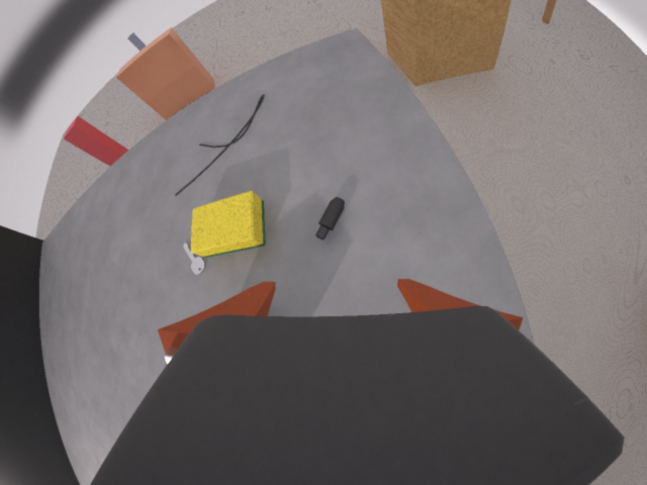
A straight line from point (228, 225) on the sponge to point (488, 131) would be 1327 mm long.
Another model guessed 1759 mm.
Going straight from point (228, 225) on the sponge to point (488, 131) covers 1327 mm.
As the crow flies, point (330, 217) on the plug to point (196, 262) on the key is 186 mm.
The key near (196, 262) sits 315 mm from the camera.
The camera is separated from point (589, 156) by 861 mm.
